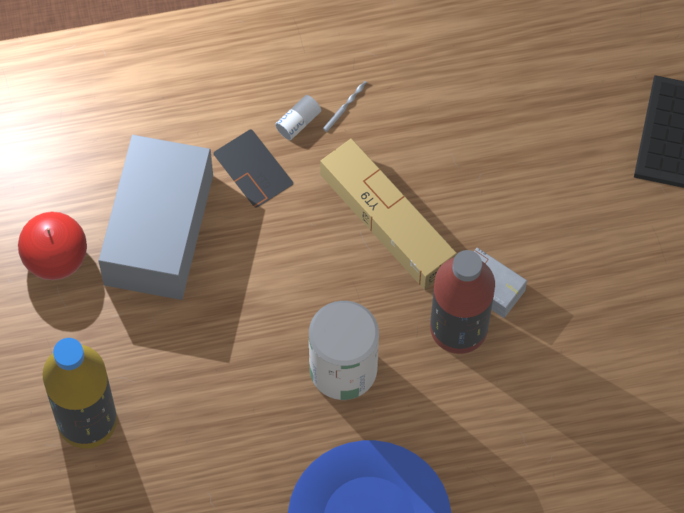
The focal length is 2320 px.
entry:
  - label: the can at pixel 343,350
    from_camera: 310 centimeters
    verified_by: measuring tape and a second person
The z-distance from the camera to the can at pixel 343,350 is 310 centimeters.
